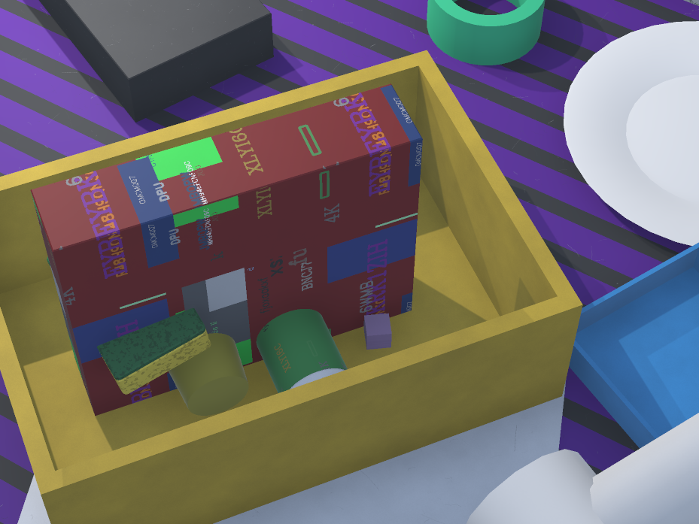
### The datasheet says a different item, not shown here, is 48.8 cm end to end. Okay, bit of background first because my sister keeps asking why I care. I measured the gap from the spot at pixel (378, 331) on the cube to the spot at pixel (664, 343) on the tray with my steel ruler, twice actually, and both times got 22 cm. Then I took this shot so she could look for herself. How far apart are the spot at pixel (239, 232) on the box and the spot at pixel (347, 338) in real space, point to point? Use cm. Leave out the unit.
18

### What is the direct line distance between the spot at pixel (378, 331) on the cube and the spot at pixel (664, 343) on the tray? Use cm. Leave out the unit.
22

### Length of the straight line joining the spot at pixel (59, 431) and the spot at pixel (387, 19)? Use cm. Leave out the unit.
49.4

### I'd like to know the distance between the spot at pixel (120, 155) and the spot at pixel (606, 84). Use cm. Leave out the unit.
43.9

